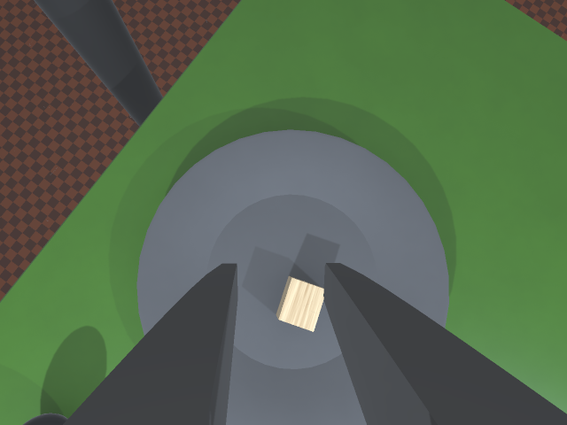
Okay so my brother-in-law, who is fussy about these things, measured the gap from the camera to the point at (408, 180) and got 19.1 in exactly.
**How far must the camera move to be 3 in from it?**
16.1 in

